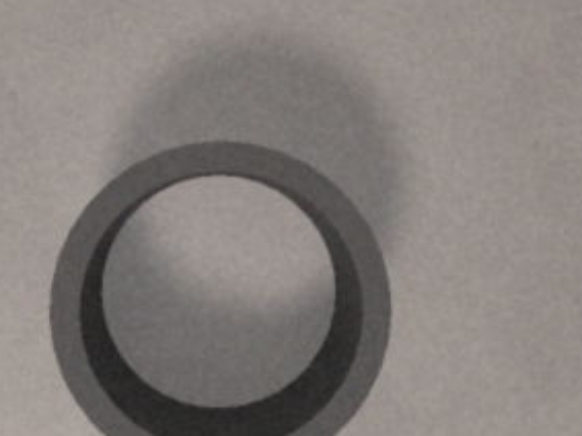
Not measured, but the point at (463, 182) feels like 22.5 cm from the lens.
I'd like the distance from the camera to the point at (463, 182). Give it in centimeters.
27.3 cm
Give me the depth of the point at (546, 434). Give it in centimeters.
27.8 cm
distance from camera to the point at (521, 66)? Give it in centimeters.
27.4 cm
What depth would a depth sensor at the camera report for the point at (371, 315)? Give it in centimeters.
22.2 cm
